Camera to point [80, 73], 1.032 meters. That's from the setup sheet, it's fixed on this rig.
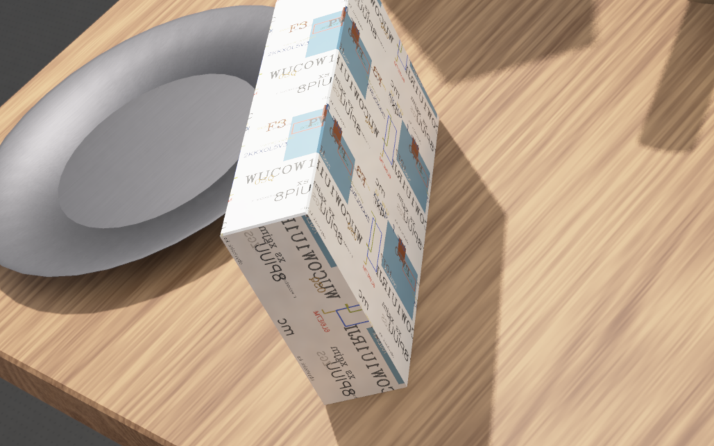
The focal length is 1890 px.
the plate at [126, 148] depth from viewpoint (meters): 0.975
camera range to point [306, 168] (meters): 0.722
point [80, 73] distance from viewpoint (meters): 1.032
